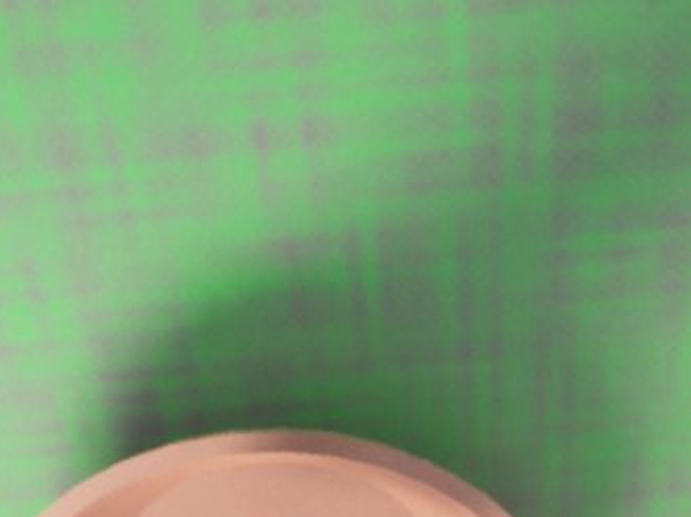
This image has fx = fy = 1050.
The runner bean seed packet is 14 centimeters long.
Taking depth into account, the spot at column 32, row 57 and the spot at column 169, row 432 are 5.4 centimeters apart.
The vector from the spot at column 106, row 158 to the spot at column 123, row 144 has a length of 0.3 centimeters.
